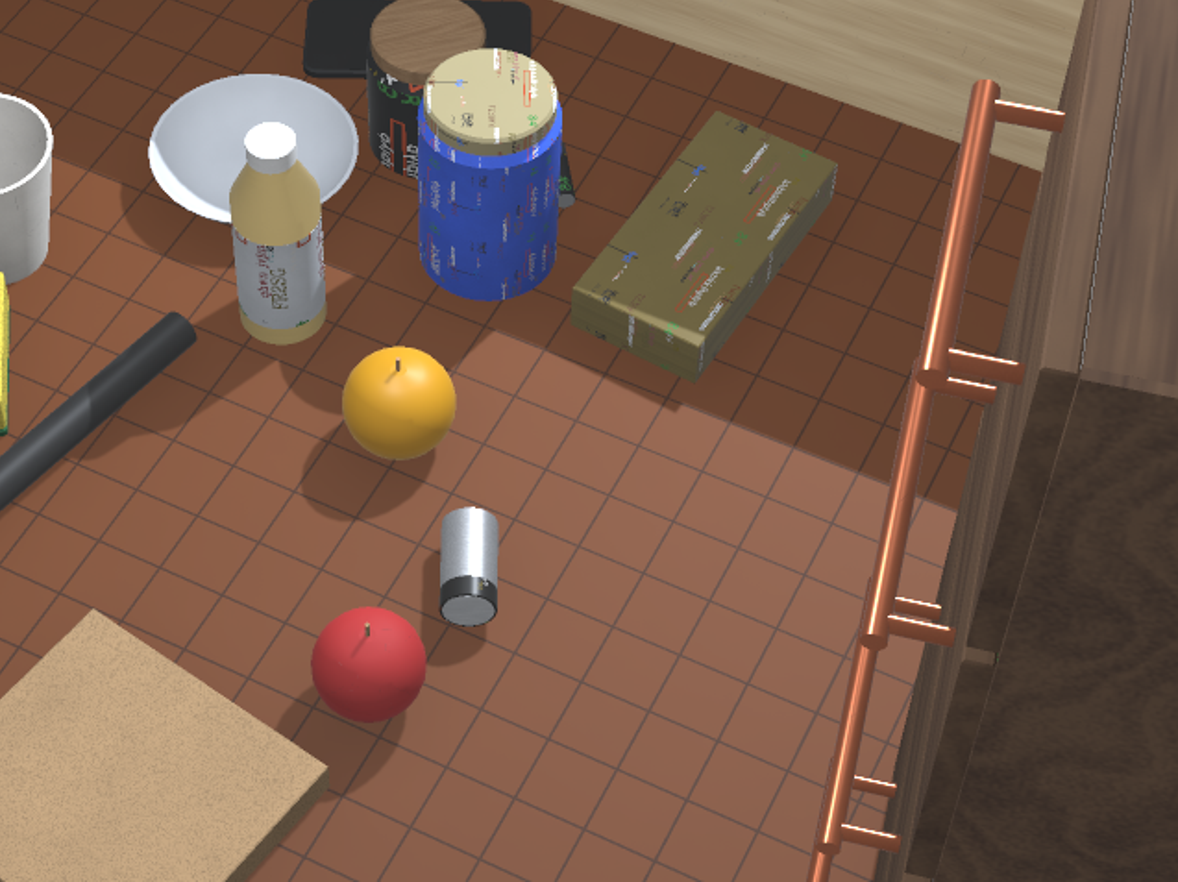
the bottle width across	0.05 metres
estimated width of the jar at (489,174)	0.09 metres
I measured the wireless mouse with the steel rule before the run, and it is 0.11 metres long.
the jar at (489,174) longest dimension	0.16 metres
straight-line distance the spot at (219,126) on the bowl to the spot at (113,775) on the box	0.51 metres
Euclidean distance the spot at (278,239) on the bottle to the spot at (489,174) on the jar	0.13 metres
